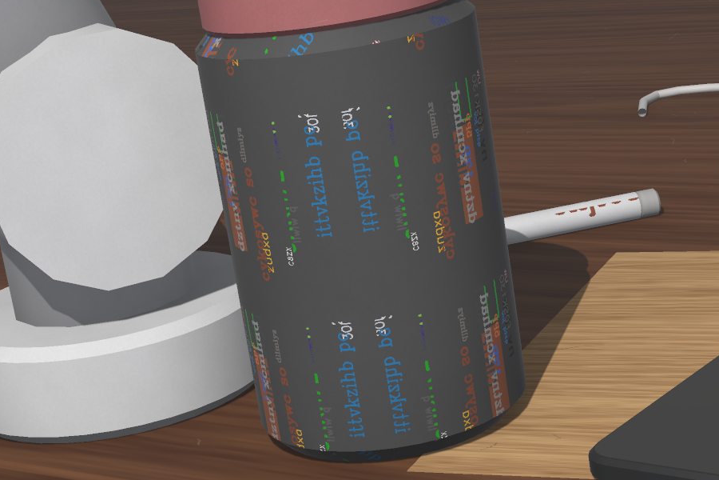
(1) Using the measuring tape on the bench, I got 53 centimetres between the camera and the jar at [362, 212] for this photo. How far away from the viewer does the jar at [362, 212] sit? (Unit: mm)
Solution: The z-distance from the camera to the jar at [362, 212] is 530 millimeters.
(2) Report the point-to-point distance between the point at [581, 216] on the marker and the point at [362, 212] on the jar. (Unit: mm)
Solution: The vector from the point at [581, 216] on the marker to the point at [362, 212] on the jar has a length of 252 millimeters.
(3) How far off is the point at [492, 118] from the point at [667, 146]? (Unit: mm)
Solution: The 3D distance between the point at [667, 146] and the point at [492, 118] comes to 151 millimeters.
